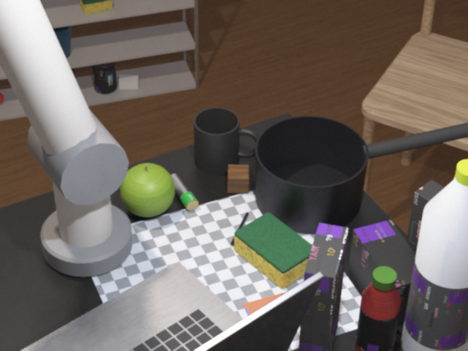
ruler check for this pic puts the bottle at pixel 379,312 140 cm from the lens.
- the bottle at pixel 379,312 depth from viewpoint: 140 cm
